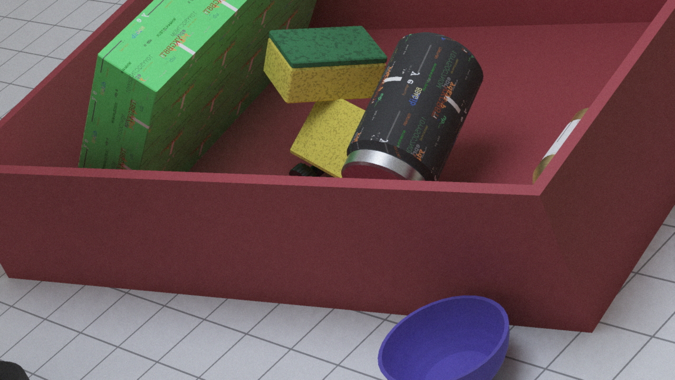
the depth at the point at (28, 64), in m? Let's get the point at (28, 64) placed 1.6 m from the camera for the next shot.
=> Its depth is about 2.02 m.
